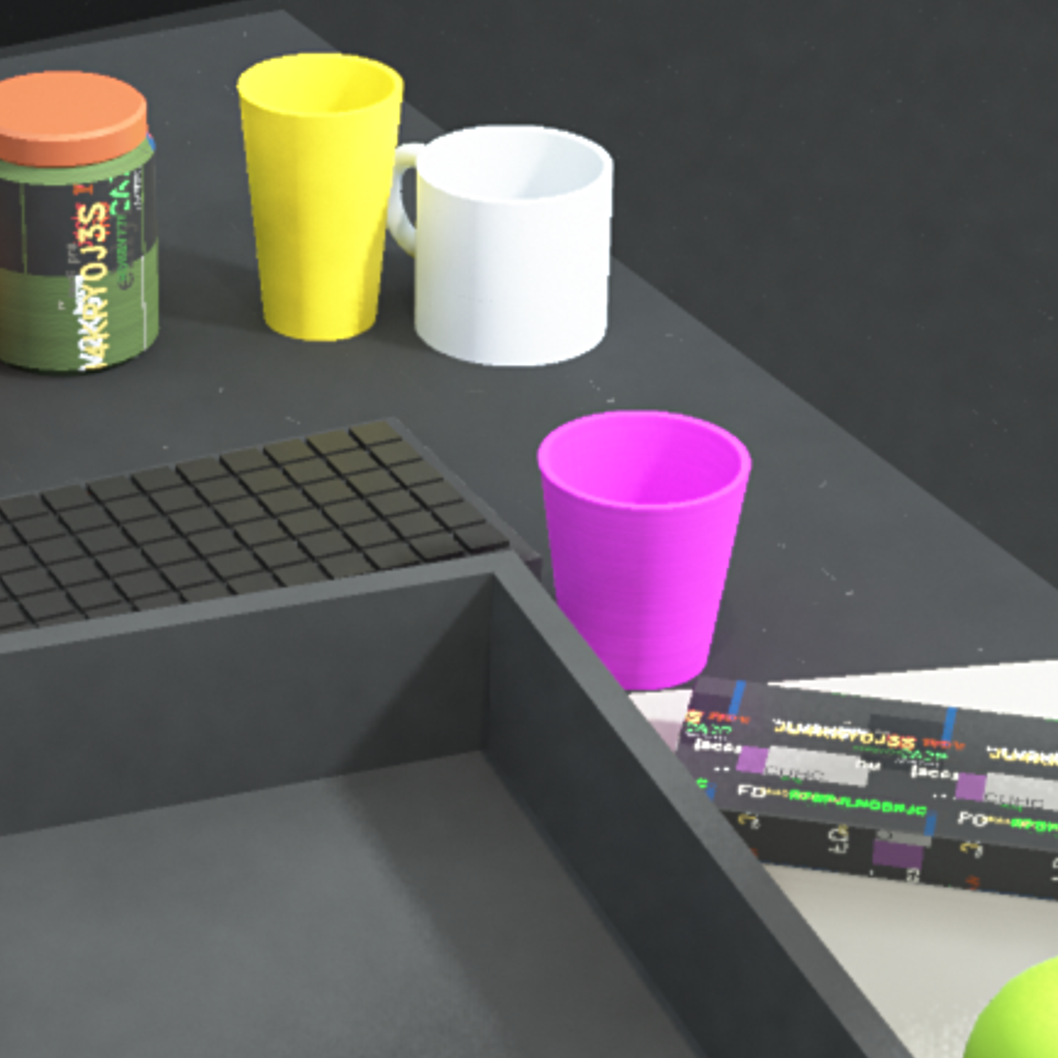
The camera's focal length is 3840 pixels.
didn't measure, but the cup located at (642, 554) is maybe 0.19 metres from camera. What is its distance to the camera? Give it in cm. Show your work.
True span ≈ 6.4 cm
Opposite edges: (552, 550), (730, 550)
Apparent span = 730 - 552 = 178 px
Distance = focal length × true span / apparent span = 3840 × 6.4 / 178 = 138.1 cm
